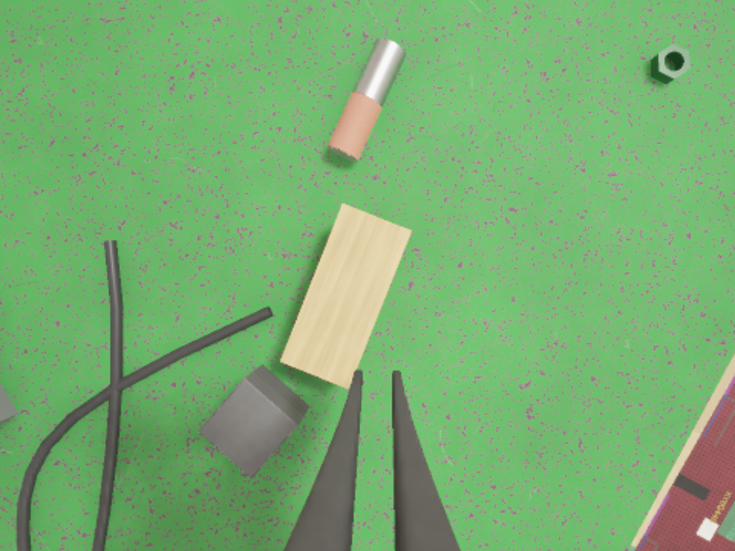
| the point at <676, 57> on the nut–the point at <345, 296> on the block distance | 0.175 m |
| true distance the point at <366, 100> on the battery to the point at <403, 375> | 0.12 m |
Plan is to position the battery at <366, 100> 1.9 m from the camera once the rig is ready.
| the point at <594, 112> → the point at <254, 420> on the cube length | 0.194 m |
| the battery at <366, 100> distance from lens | 0.203 m |
